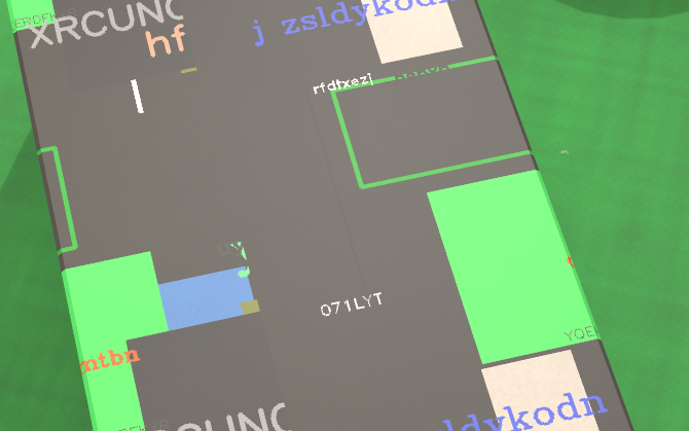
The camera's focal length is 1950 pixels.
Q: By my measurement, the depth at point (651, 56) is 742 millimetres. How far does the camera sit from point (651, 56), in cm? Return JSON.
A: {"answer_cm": 74.2}
